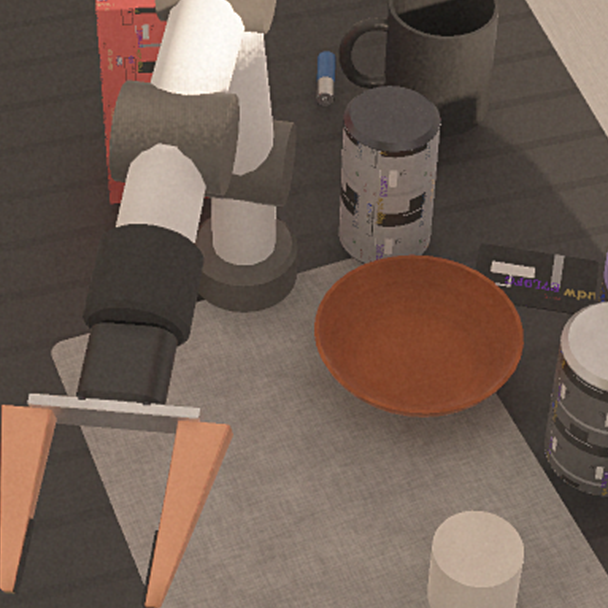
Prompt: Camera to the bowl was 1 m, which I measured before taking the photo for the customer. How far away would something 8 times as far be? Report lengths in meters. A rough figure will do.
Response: 8 m.

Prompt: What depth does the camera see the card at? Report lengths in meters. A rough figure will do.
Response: Roughly 1 m.

